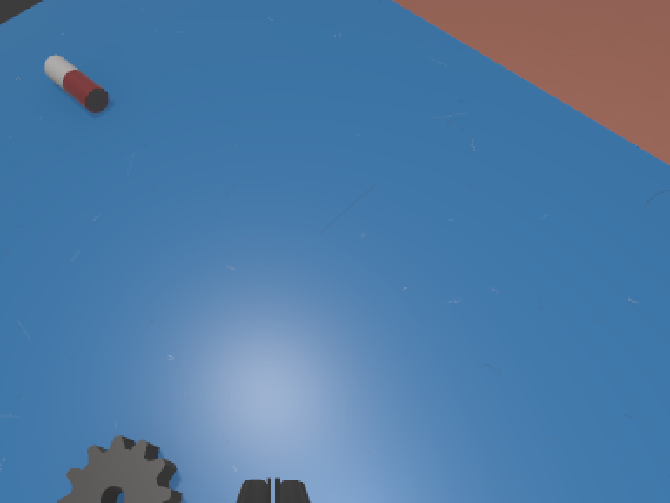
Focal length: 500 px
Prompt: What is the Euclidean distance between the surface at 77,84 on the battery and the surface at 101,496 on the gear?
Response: Approx. 208 millimeters.

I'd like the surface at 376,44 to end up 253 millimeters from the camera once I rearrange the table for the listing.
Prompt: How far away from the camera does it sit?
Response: Approx. 263 millimeters.

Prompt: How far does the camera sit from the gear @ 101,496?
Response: Approx. 152 millimeters.

